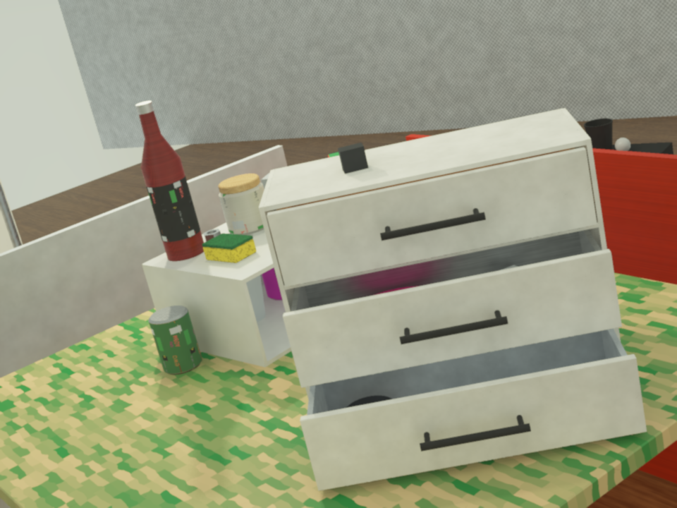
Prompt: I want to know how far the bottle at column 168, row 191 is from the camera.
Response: 2 metres

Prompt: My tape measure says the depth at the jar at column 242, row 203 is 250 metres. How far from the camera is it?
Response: 250 metres can't be right. It looks like about 2.1 metres.

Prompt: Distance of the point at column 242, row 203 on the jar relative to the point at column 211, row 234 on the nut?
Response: 0.1 metres

